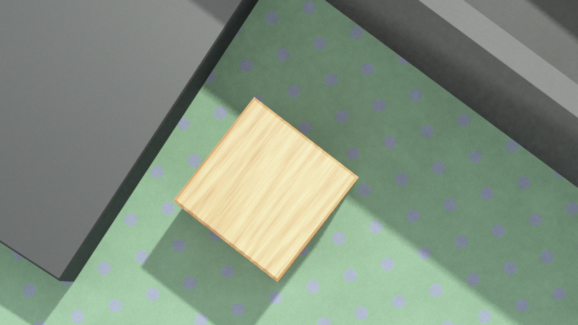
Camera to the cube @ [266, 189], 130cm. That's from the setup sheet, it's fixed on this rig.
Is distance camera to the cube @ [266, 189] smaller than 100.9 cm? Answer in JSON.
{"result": false}

